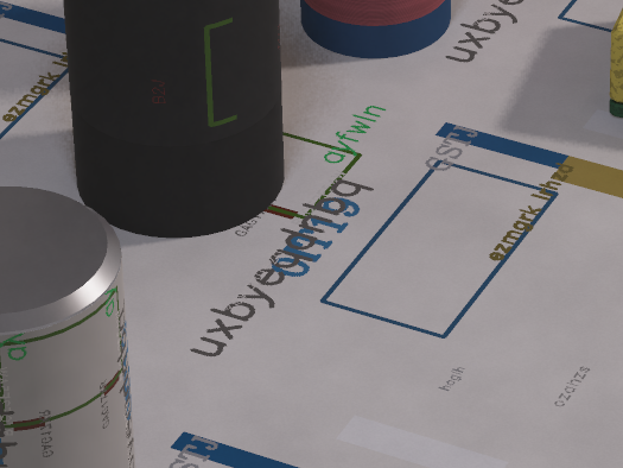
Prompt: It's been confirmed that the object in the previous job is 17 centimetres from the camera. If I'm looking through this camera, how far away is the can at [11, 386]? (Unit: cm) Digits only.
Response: 114.4

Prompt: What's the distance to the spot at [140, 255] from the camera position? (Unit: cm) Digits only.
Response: 134

